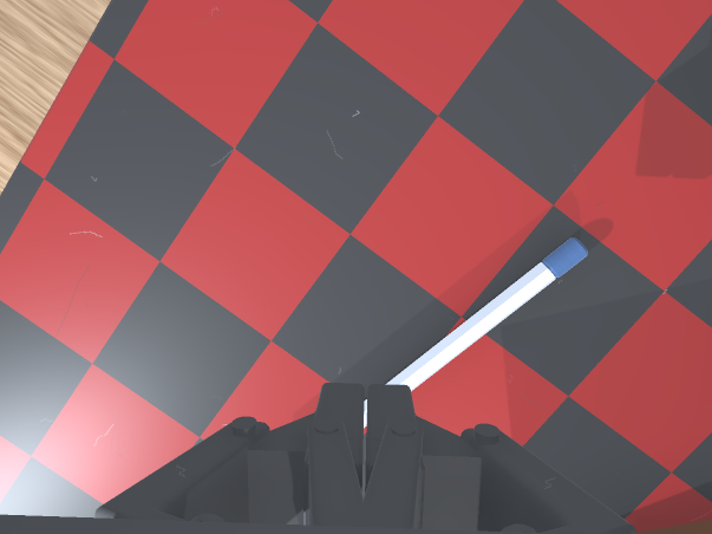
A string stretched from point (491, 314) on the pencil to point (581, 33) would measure 0.094 m.
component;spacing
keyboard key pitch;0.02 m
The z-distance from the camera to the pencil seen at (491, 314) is 0.161 m.
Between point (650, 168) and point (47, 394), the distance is 0.232 m.
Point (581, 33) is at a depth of 0.149 m.
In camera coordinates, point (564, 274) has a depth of 0.164 m.
